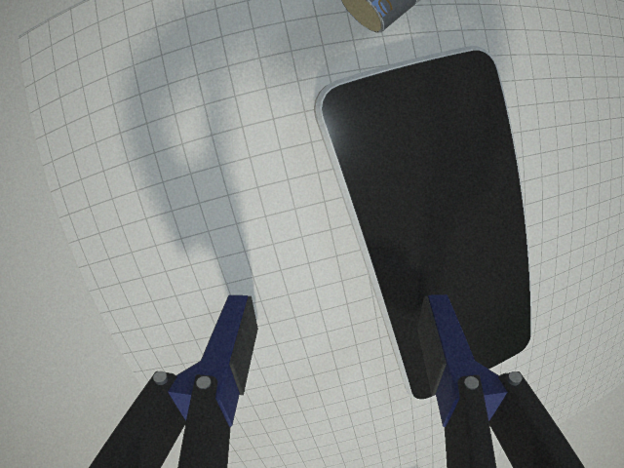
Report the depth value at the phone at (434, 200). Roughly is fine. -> 13 centimeters.
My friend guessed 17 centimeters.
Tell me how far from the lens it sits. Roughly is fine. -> 13 centimeters.
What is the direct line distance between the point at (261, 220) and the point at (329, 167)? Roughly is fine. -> 3 centimeters.
